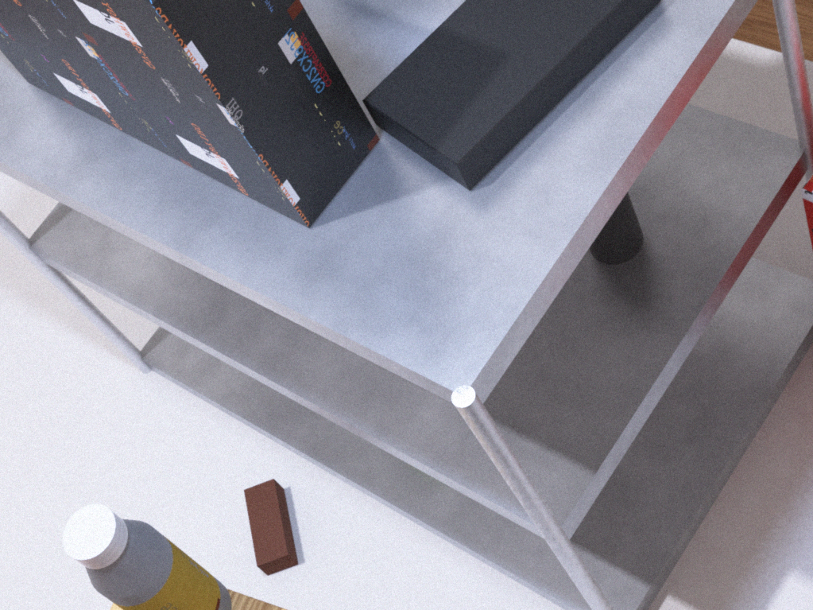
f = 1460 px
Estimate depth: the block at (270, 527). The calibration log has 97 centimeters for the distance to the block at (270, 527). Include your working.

Distance from the camera = 97.0 cm (as stated)
So the depth is 97.0 cm.
